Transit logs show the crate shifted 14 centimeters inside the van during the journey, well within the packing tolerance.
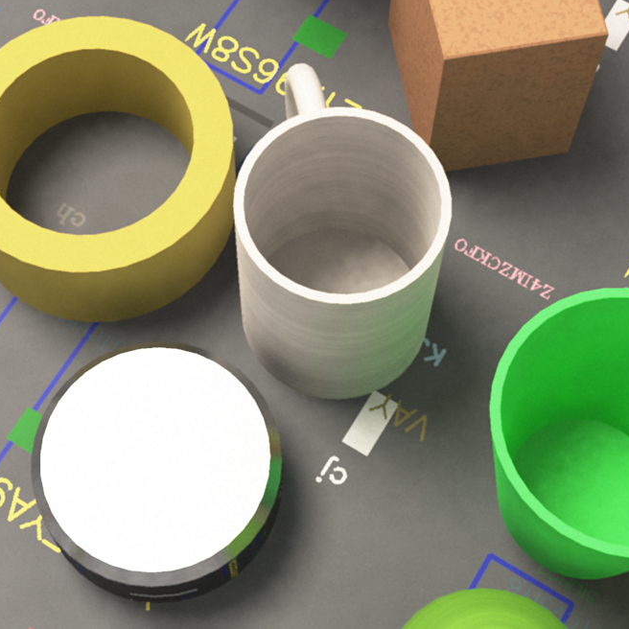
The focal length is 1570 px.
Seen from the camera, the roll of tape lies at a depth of 60.4 centimeters.
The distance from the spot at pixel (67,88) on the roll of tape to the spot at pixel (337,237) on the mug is 11.8 centimeters.
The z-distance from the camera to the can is 52.4 centimeters.
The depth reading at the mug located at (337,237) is 59.3 centimeters.
